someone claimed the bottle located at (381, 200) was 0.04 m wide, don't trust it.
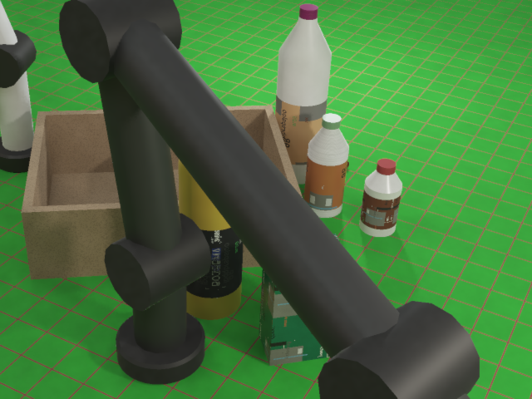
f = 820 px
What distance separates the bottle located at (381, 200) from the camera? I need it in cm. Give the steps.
Actual size ≈ 5.6 cm
Opposite edges: (363, 195), (399, 200)
Size in the image = √((399 − 363)² + (200 − 195)²) = 36 px
Depth = focal length × actual size ÷ size in the image = 820 × 5.6 ÷ 36 = 127.6 cm
